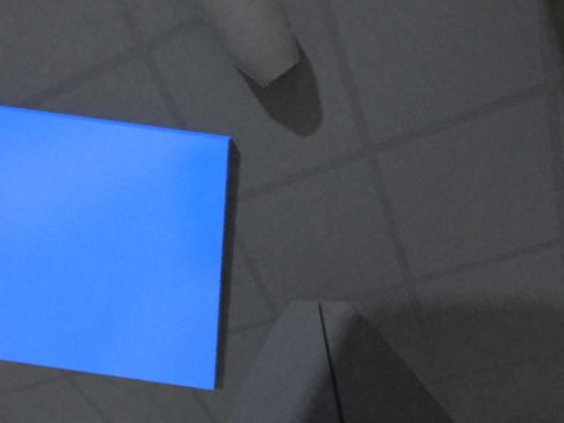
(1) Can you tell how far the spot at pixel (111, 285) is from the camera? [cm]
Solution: 7.9 centimeters
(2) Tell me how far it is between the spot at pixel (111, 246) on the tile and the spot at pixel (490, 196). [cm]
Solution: 8 centimeters
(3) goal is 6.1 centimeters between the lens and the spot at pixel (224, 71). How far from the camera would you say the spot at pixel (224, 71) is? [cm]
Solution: 6.2 centimeters
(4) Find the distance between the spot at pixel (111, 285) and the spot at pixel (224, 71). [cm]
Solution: 5.5 centimeters
